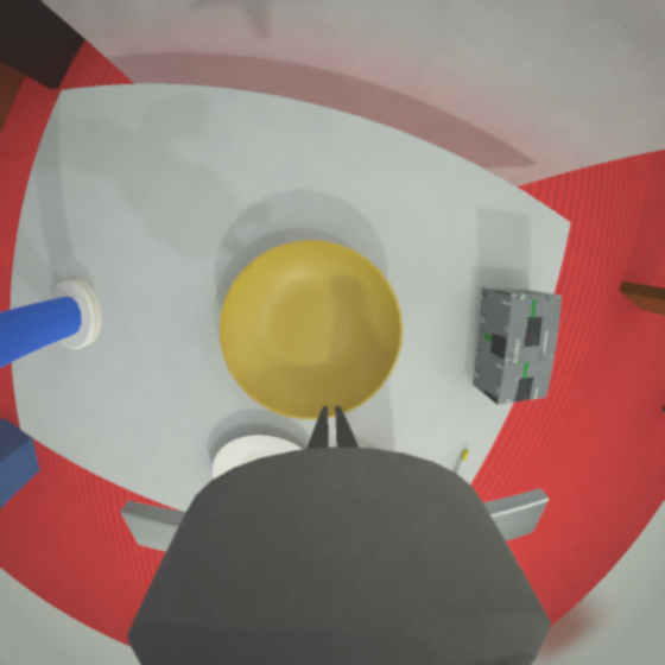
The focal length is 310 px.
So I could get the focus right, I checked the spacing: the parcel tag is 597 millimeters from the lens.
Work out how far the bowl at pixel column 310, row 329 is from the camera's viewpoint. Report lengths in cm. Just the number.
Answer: 33.2
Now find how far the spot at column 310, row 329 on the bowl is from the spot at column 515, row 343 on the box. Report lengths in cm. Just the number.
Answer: 22.3
